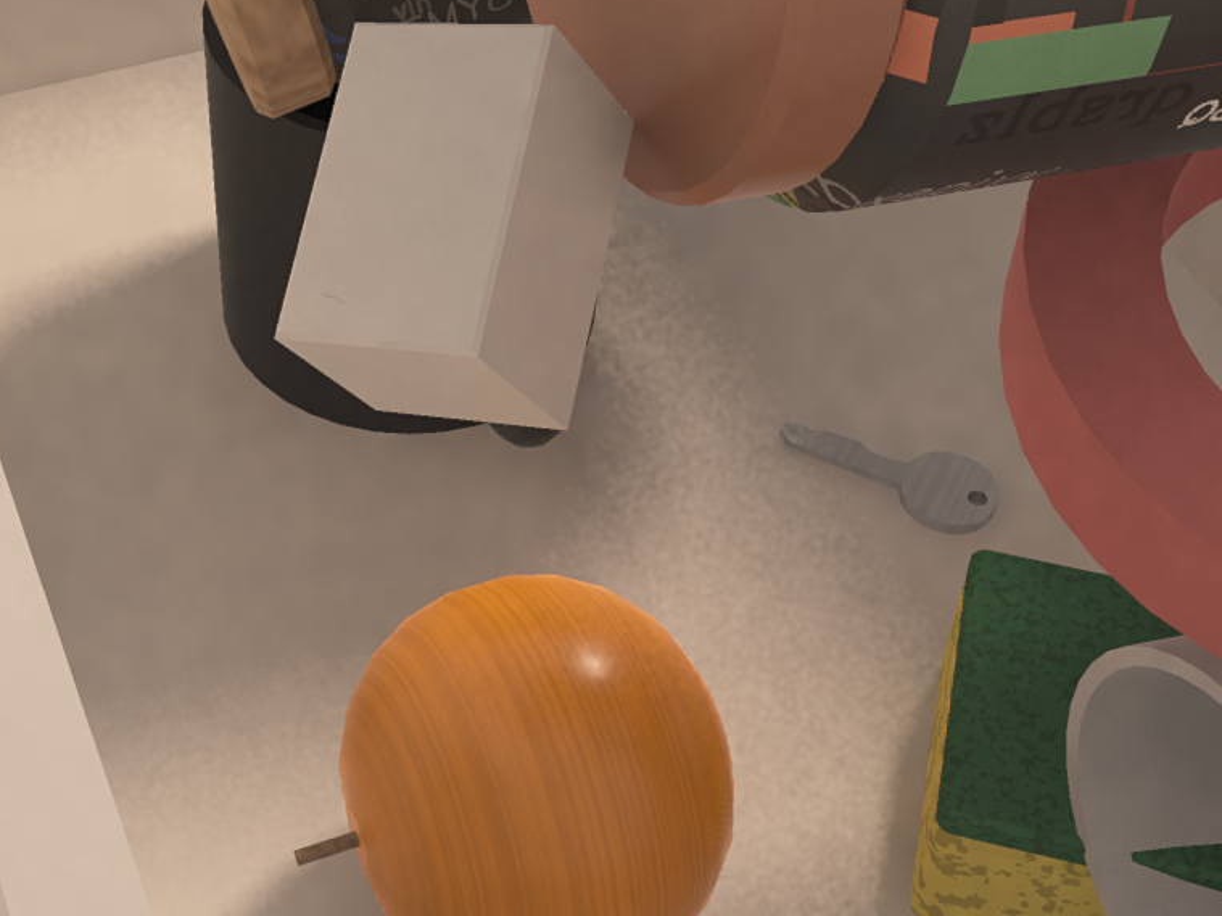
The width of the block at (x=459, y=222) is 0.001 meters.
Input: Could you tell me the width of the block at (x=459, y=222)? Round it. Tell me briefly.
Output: I think there's been a mix-up: it looks like 0.04 meters, not 0.001 meters.
